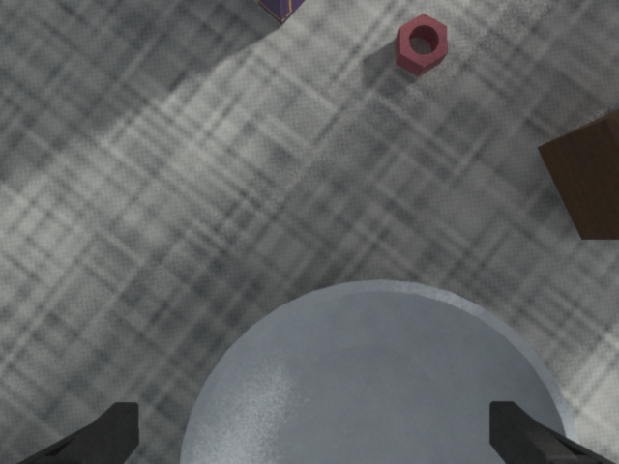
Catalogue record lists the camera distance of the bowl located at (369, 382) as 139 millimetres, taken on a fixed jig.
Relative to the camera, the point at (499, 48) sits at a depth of 145 millimetres.
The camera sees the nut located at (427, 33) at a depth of 141 millimetres.
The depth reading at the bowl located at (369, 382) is 139 millimetres.
